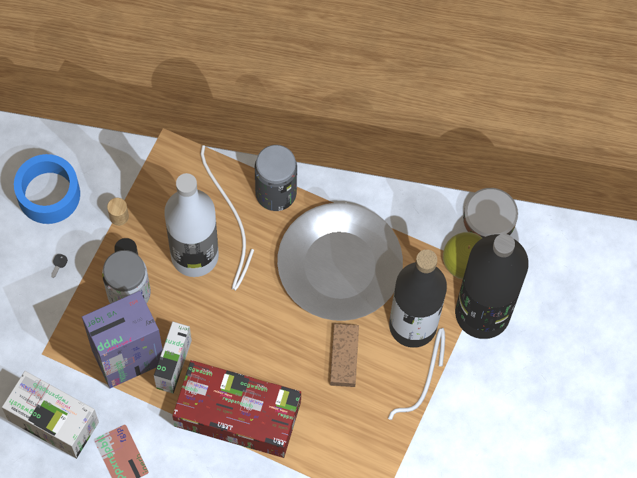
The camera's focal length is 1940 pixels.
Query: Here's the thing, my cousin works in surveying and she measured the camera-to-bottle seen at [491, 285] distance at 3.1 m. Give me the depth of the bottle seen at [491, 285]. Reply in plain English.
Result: The camera is 3.1 m from the bottle seen at [491, 285].
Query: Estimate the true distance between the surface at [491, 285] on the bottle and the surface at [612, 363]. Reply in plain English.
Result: Straight line: 0.35 m.
